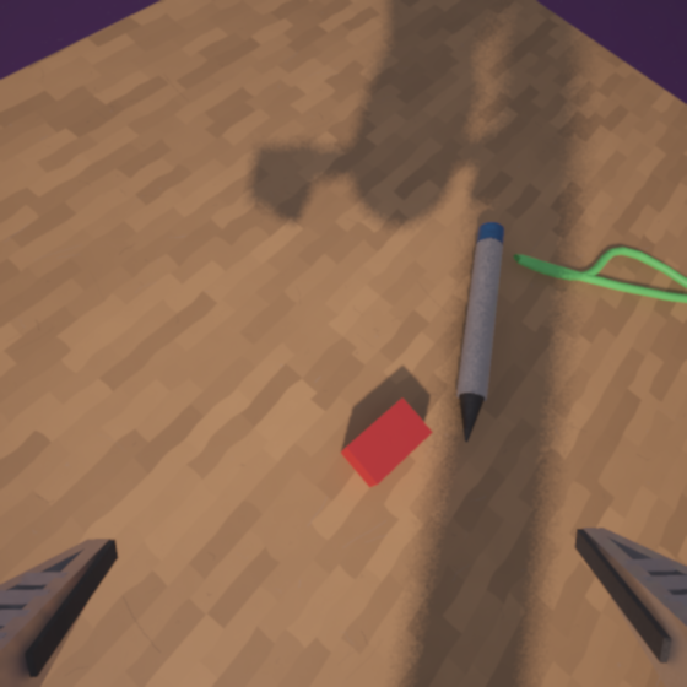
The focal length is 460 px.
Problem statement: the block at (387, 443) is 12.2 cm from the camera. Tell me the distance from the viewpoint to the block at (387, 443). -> 12.2 cm.
